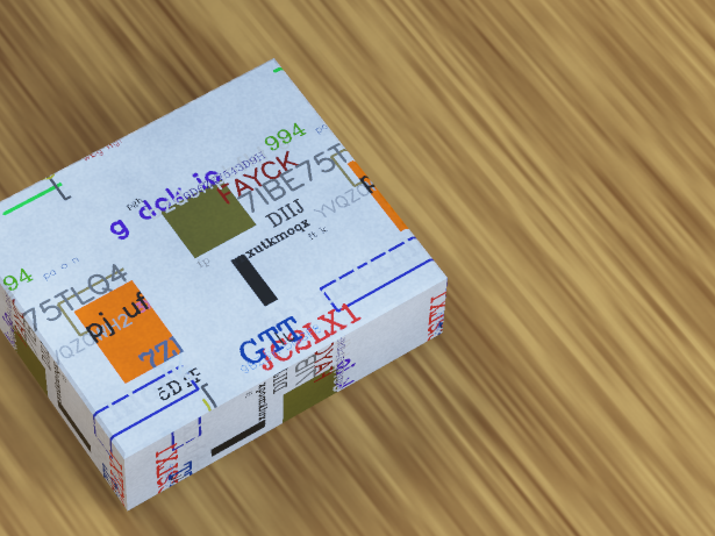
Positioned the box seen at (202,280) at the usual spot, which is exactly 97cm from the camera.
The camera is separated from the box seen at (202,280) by 97cm.
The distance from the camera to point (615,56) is 106cm.
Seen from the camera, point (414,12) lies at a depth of 107cm.
